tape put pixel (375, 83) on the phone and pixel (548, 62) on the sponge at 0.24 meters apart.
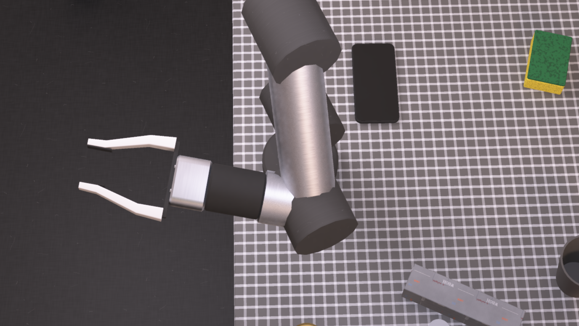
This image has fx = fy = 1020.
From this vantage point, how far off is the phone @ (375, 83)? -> 1.42 meters.
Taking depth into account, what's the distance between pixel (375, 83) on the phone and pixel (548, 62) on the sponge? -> 0.24 meters.
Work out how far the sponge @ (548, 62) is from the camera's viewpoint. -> 1.41 meters.
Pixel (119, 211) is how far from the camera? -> 1.93 meters.
